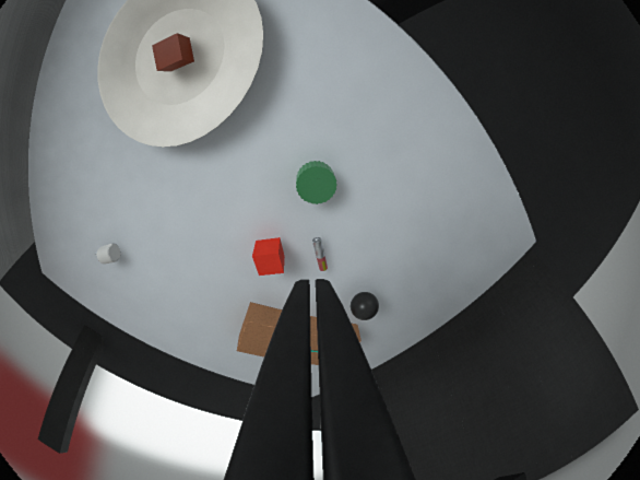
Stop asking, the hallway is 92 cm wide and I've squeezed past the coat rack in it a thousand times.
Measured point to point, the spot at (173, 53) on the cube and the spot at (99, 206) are 22 cm apart.
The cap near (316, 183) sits 21 cm from the camera.
